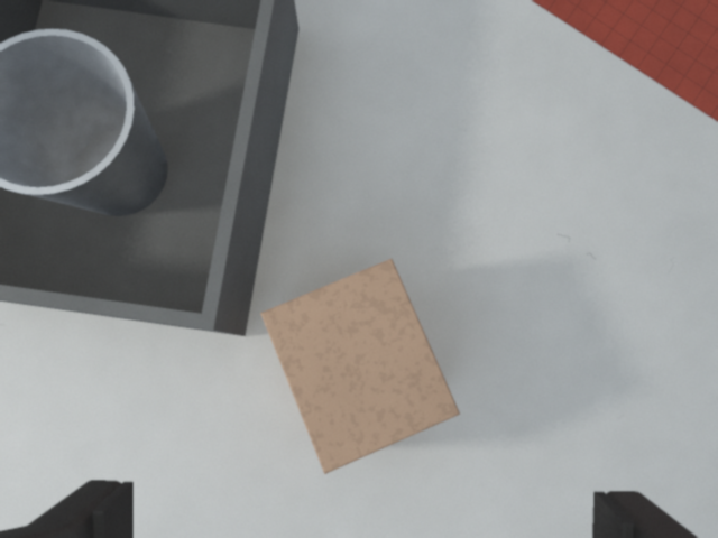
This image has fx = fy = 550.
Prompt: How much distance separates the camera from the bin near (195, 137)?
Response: Roughly 0.313 meters from the viewpoint.

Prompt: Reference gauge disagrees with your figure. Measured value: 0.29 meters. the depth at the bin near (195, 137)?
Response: The stated value is 0.29 meters.

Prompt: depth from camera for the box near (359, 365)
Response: It's 0.217 meters away.

